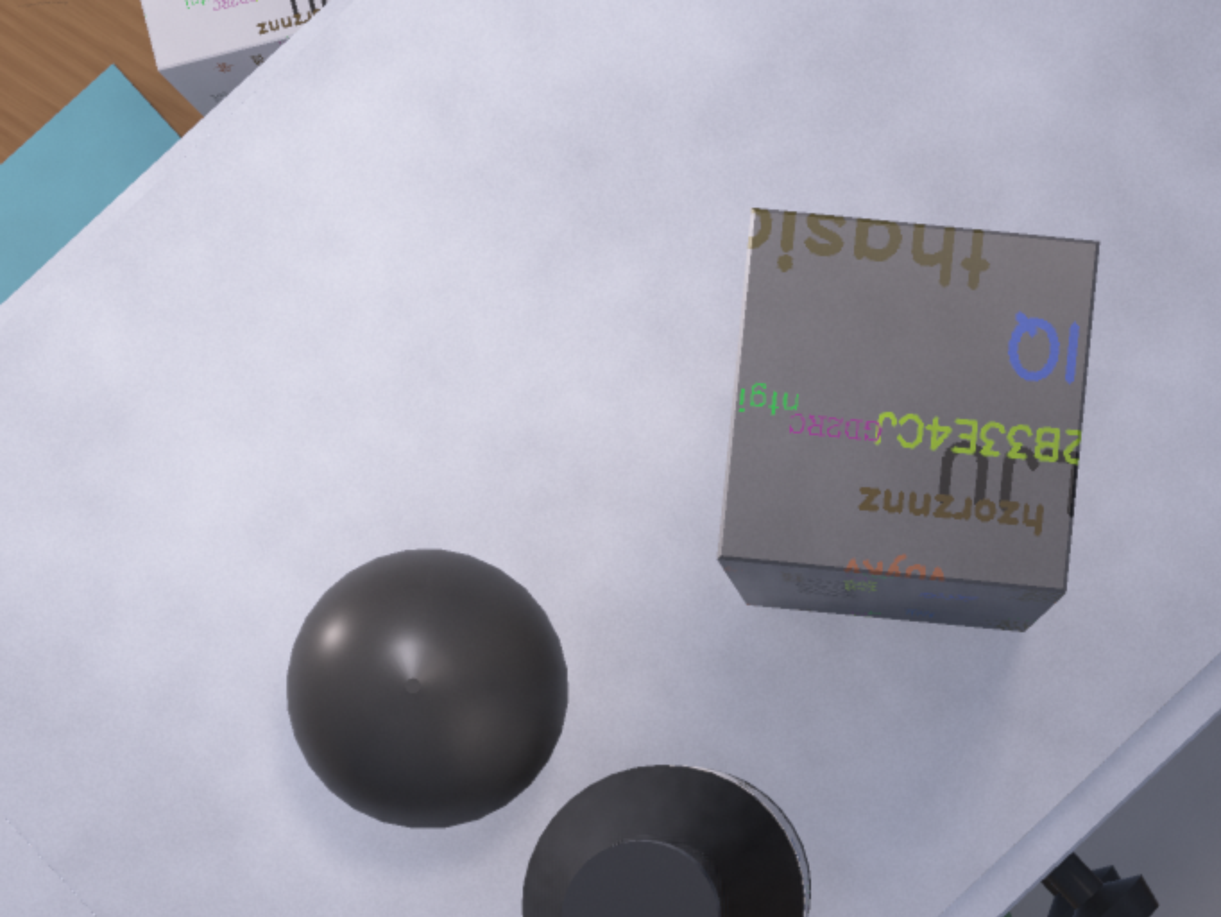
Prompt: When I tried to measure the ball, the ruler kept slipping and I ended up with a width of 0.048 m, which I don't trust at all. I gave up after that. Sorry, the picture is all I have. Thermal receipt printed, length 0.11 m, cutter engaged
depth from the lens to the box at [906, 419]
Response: 0.828 m from the camera.

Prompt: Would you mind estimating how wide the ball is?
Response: roughly 0.065 m

